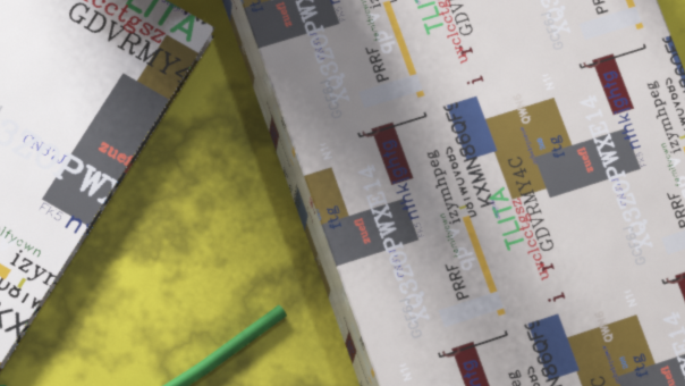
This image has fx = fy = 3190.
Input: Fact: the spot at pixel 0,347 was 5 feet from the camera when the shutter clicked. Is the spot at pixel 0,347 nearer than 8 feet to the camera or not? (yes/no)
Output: Yes
